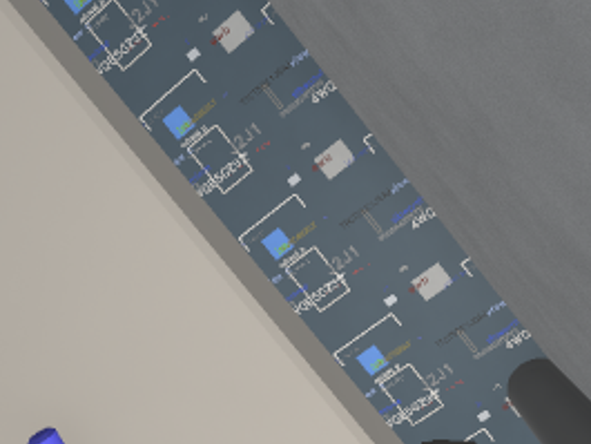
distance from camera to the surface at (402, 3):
10.4 inches
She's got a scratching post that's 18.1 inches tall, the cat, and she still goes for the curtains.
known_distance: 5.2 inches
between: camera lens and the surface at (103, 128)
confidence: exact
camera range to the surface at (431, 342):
37.2 inches
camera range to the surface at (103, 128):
5.2 inches
